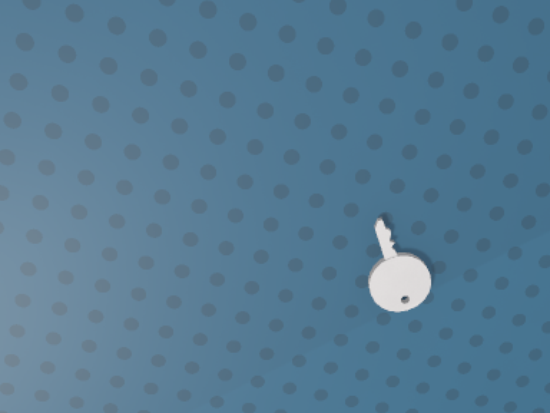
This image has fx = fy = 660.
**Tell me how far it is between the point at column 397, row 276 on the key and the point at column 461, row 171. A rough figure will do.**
5 cm

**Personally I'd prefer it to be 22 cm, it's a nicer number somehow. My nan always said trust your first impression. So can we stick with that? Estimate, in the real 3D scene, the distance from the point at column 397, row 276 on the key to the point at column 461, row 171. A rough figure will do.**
5 cm

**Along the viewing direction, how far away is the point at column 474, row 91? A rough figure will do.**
26 cm

